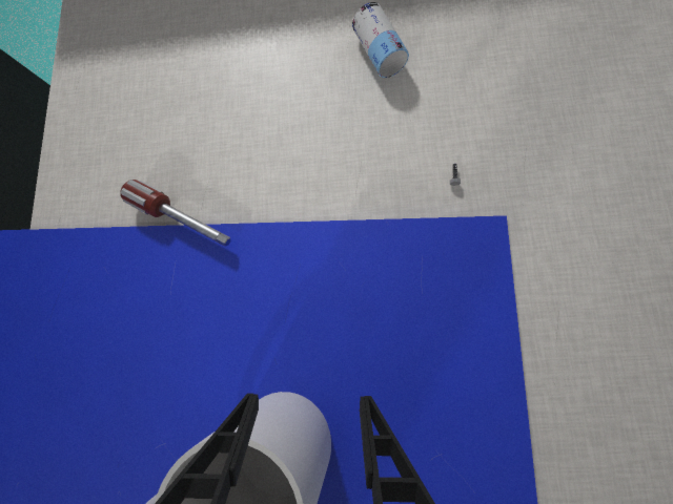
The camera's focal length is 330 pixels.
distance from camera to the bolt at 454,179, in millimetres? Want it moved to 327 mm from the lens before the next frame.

298 mm

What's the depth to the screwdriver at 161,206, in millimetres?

310 mm

